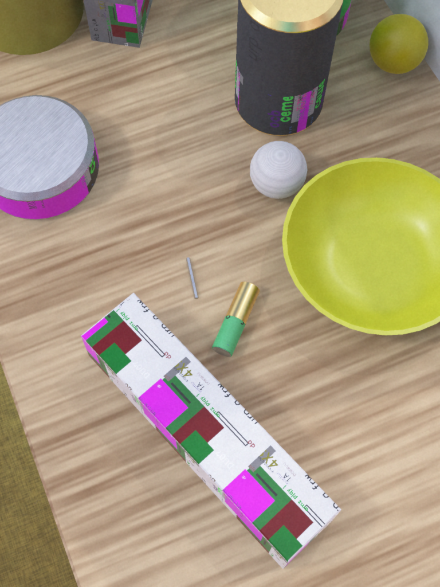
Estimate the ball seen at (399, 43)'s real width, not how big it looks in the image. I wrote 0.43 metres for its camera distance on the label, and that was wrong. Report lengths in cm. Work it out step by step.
Distance from the camera: about 64.0 cm
Edge pixels: (369, 43), (427, 43)
Span in the image = 427 - 369 = 58 px
Focal length: about 880 px
True span = distance from the camera * span in the image / focal length = 64.0 * 58 / 880 = 4.2 cm
